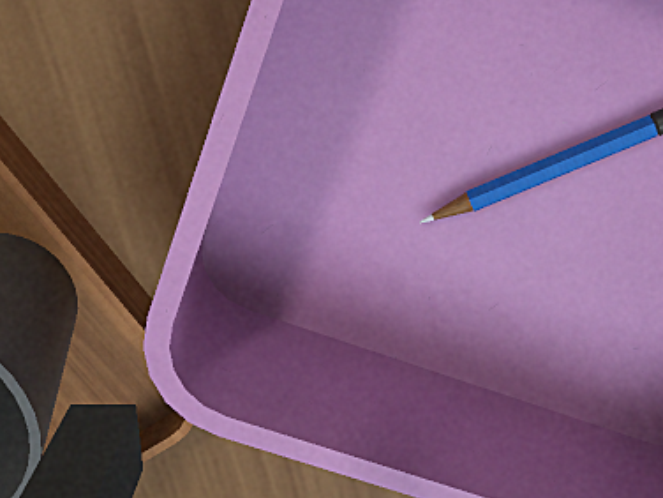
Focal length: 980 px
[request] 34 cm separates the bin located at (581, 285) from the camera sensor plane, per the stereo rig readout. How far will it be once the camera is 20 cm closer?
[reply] That would be 14 cm.
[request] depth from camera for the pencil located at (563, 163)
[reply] Depth: 31.5 cm.
